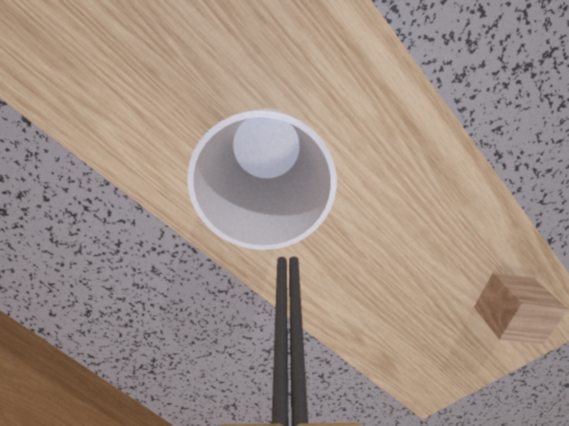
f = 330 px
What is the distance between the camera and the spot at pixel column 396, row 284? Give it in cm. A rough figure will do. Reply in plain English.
It's 31 cm away.
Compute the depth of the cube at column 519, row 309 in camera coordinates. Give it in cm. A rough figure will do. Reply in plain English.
About 28 cm.
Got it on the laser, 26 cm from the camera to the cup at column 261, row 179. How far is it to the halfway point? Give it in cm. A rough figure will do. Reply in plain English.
That would be 13 cm.
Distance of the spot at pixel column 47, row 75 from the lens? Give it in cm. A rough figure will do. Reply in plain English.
The depth is 23 cm.
